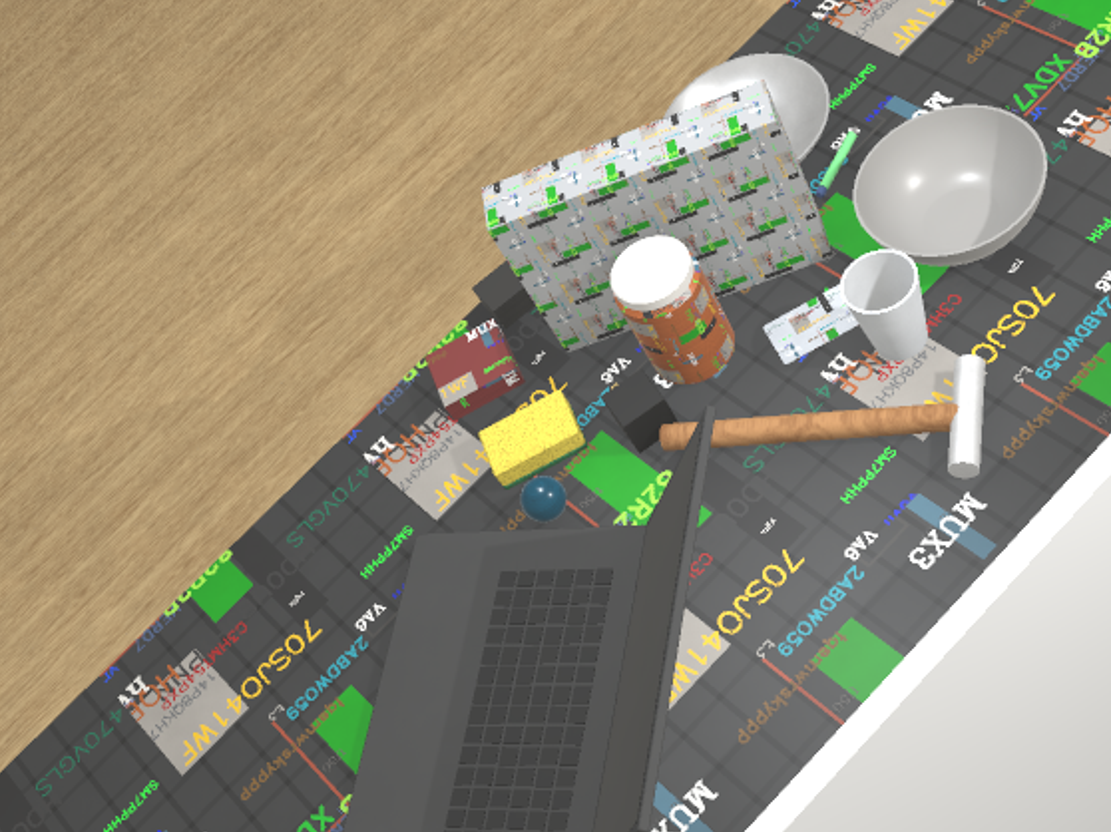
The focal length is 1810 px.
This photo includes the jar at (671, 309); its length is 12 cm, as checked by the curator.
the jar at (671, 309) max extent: 12 cm.
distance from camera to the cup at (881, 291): 135 cm.
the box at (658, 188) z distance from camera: 134 cm.
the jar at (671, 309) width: 7 cm.
